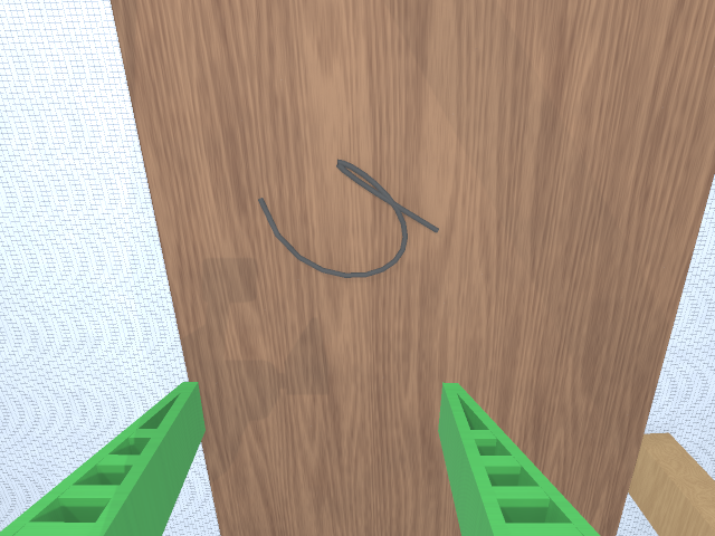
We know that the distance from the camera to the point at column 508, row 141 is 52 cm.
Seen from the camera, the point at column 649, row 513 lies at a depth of 201.6 cm.
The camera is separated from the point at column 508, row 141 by 52 cm.
